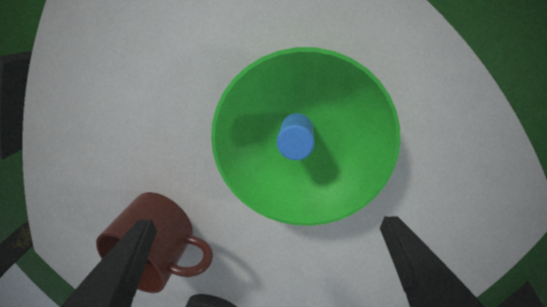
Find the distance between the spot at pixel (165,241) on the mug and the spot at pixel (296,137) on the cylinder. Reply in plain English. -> The vector from the spot at pixel (165,241) on the mug to the spot at pixel (296,137) on the cylinder has a length of 15.7cm.
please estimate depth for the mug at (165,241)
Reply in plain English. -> The z-distance from the camera to the mug at (165,241) is 21.3cm.
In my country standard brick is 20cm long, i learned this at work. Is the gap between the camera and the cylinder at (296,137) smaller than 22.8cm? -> Yep.
